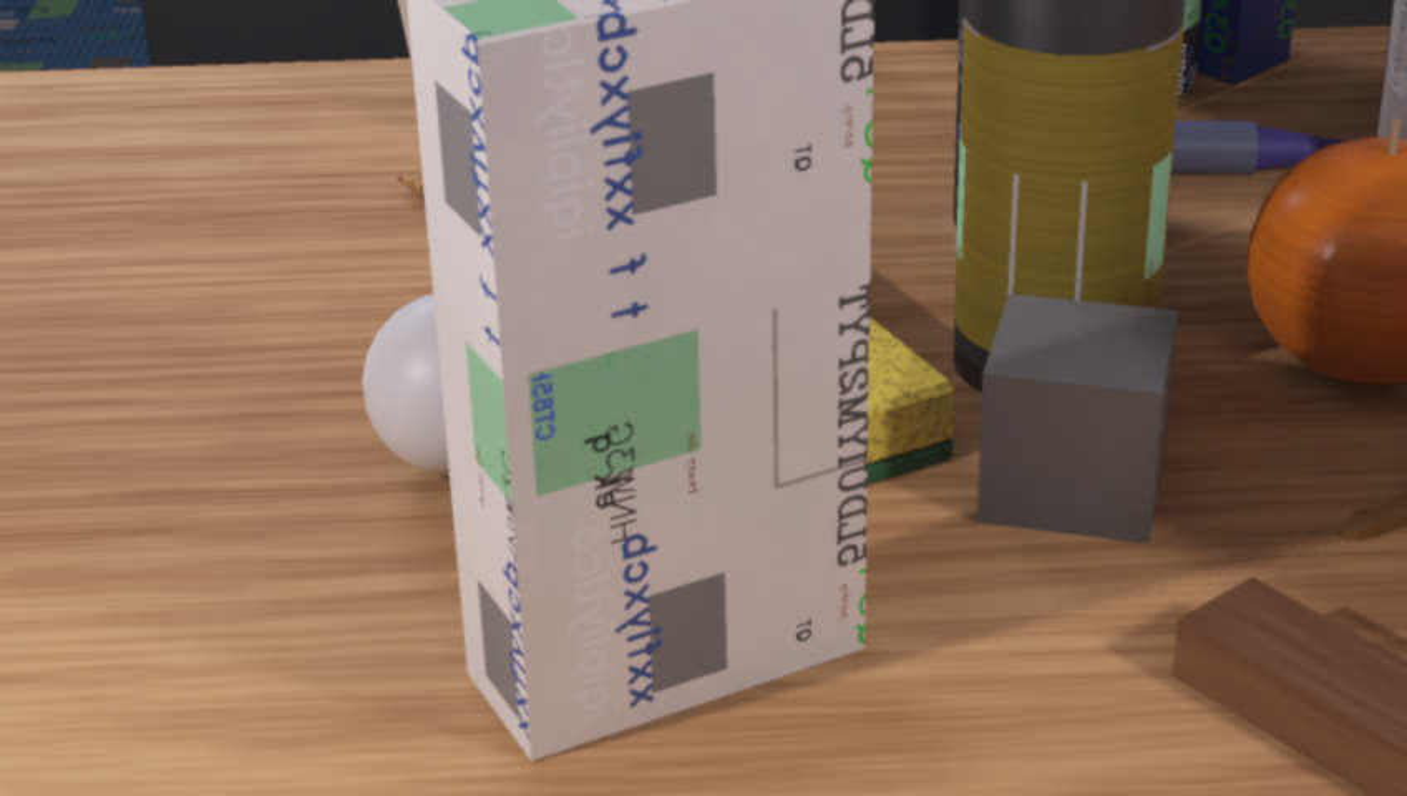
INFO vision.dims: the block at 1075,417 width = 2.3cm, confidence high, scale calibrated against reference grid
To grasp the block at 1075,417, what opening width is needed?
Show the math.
True size = 2.3 cm (from the question)
No estimate is needed, so the answer is 2.3 cm.
